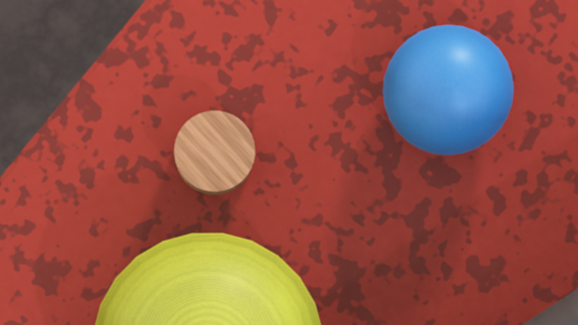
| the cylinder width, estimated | 2.6 centimetres. |
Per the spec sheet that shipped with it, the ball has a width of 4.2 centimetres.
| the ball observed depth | 74.9 centimetres. |
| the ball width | 4.2 centimetres. |
